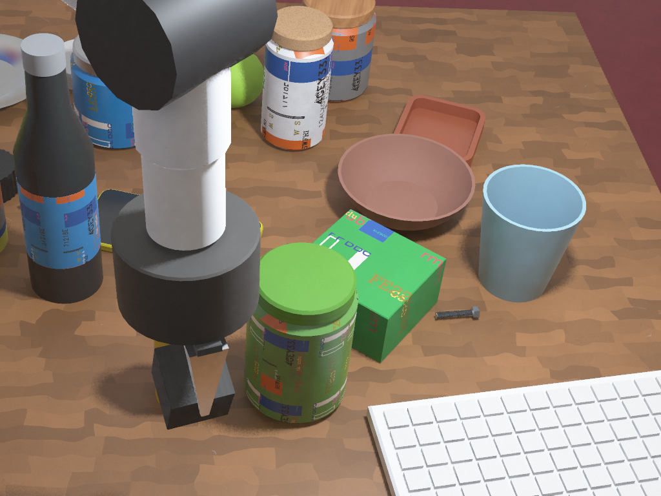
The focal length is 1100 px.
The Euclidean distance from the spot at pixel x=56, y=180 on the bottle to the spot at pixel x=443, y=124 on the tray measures 45.8 cm.
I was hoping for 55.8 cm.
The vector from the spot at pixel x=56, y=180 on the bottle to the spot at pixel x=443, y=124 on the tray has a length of 45.8 cm.
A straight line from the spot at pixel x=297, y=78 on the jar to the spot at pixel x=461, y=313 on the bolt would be 27.2 cm long.
